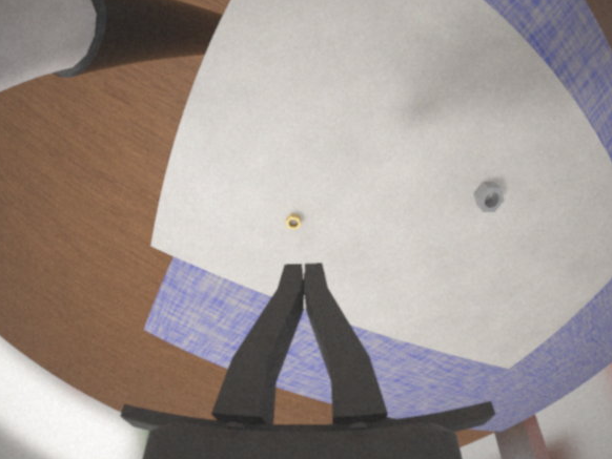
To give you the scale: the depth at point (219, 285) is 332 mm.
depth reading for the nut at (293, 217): 268 mm
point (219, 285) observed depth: 332 mm
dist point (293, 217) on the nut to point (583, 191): 333 mm
